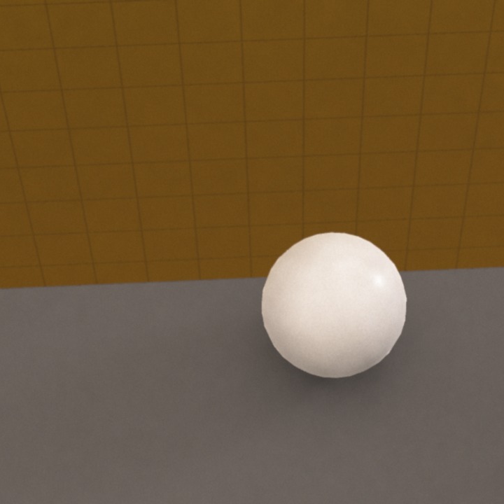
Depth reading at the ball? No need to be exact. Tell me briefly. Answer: 64 centimetres.
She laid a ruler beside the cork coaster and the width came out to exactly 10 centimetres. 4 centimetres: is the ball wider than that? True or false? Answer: True
